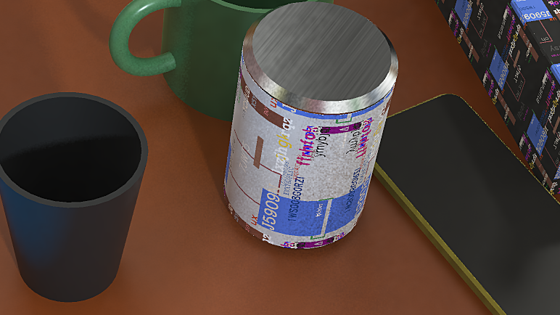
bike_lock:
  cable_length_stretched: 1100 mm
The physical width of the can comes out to 72 mm.
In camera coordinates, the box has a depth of 769 mm.
